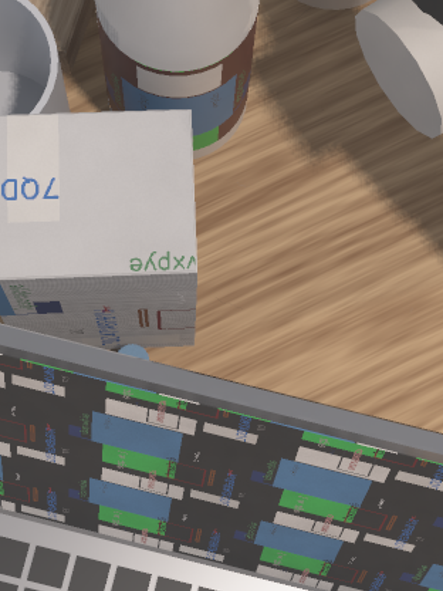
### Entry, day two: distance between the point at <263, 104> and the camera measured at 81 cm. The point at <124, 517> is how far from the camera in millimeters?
717

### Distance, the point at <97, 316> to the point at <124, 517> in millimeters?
90

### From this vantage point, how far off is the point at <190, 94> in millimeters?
705

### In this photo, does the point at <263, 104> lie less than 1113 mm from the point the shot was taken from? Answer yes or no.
Yes.

